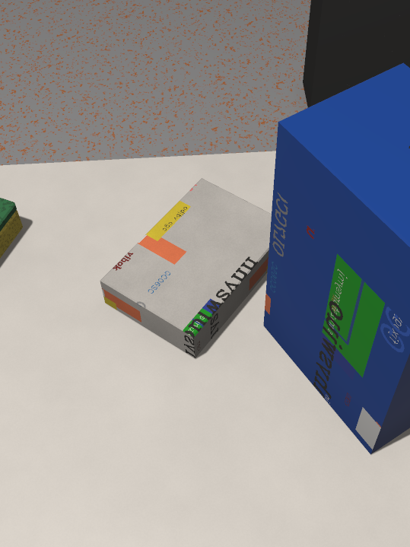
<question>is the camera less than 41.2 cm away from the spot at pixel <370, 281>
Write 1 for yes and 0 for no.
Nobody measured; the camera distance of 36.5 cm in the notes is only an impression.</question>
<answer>1</answer>
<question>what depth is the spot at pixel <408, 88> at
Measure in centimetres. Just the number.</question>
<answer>31.8</answer>
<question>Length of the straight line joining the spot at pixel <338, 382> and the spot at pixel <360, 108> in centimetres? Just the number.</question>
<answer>14</answer>
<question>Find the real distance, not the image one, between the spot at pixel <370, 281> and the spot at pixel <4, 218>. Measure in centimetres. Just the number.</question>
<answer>24.6</answer>
